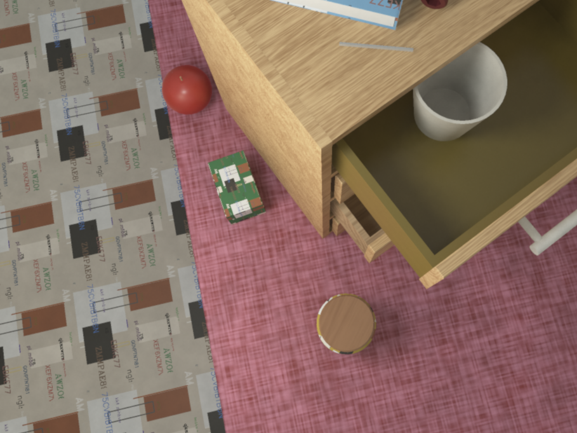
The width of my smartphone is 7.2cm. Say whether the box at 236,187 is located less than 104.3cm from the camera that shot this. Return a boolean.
True

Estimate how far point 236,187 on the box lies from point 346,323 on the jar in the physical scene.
~26cm.

